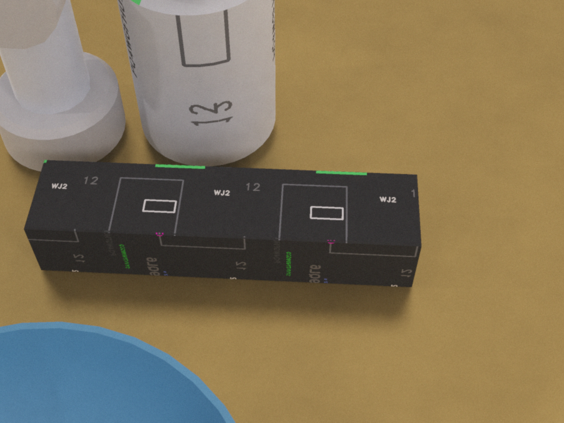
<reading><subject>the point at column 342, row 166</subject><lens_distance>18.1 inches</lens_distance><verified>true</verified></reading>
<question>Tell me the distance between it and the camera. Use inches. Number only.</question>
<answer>18.1</answer>
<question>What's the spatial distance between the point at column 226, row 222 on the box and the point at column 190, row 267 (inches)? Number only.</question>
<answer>1.4</answer>
